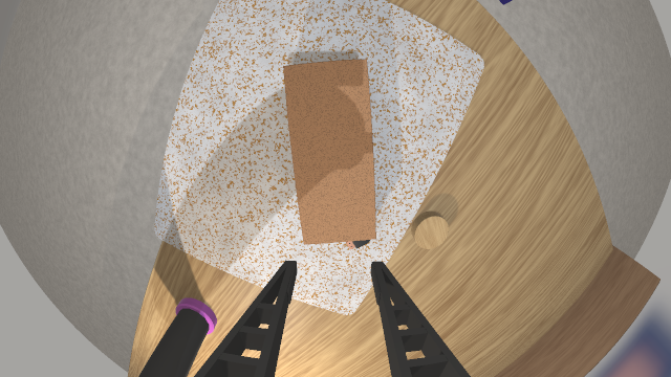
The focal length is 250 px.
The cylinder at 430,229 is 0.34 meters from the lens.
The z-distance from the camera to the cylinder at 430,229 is 0.34 meters.
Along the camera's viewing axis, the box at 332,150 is 0.274 meters out.
